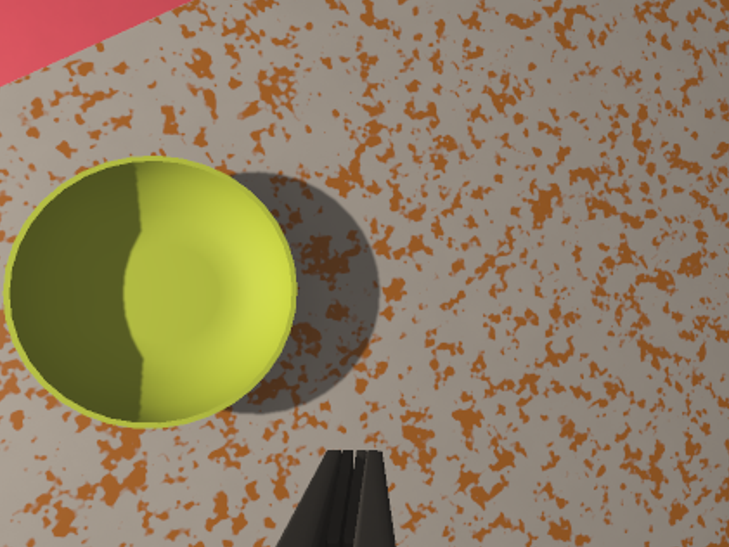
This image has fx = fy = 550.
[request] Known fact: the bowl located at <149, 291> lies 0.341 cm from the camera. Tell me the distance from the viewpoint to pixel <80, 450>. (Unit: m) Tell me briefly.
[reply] I'd say 0.329 m.
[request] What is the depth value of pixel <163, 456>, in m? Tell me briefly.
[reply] I'd estimate 0.337 m.
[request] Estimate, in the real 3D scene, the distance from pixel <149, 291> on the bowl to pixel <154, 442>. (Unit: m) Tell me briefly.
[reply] Approximately 0.091 m.
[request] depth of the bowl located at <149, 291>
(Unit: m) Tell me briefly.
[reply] It looks closer to 0.341 m, so I'd double-check that 0.341 cm.
